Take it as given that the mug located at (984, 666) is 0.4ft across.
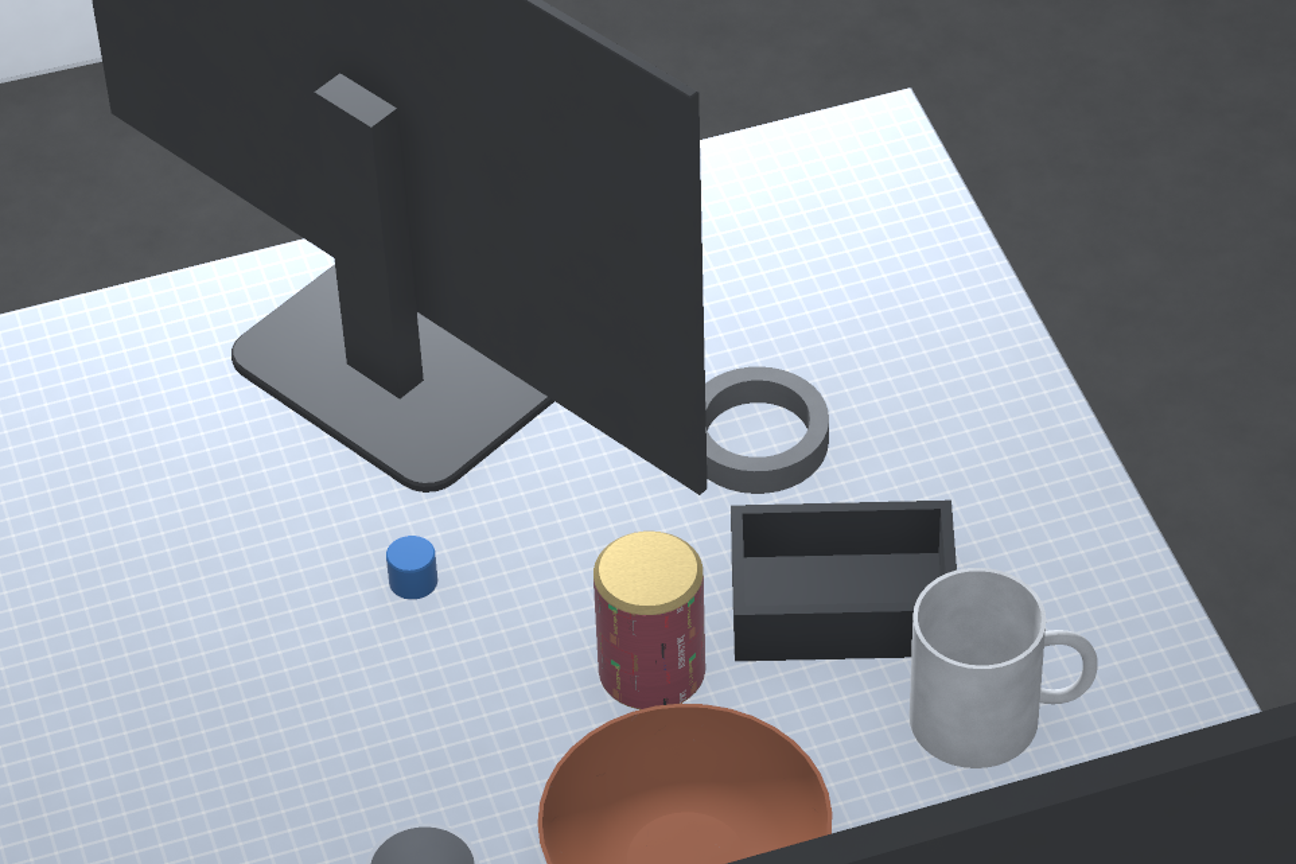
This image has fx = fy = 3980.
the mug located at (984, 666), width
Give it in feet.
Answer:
0.4
